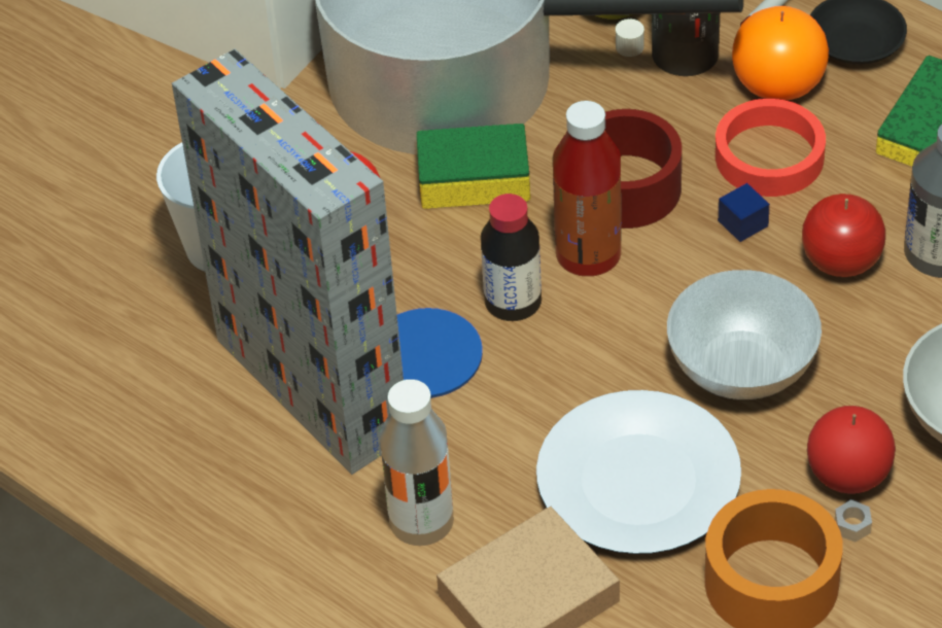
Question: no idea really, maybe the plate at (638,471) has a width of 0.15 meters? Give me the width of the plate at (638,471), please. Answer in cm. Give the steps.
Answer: Distance from the camera ≈ 200.8 cm
Edges: (537, 471), (740, 471)
Span in the image = 740 - 537 = 203 px
Focal length ≈ 2640 px
Real span = distance from the camera × span in the image / focal length = 200.8 × 203 / 2640 = 15.4 cm
